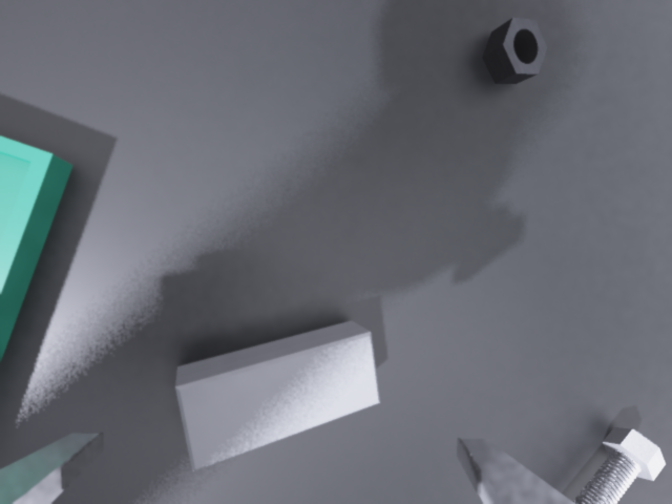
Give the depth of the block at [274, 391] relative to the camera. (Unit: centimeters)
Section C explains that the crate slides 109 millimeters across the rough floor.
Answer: 12.9 cm.
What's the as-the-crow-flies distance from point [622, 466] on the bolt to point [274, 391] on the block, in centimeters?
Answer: 23.4 cm.
